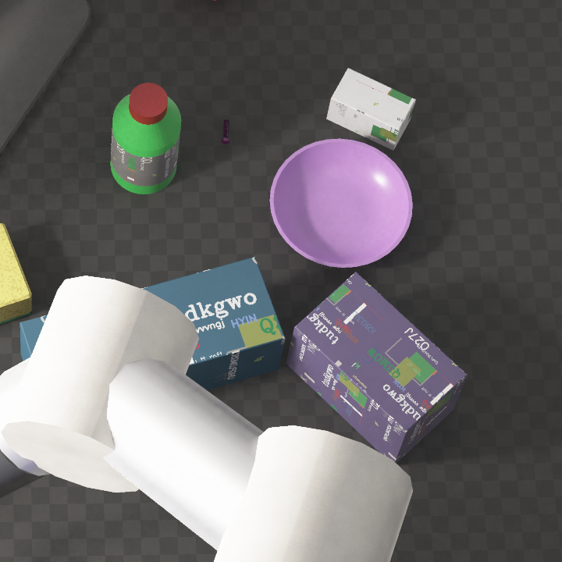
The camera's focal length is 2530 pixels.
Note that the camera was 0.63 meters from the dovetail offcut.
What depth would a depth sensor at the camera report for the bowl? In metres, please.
Approximately 2.05 meters.
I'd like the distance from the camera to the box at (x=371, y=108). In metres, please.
Approximately 2.04 meters.
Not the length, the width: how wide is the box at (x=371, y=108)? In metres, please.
Approximately 0.06 meters.
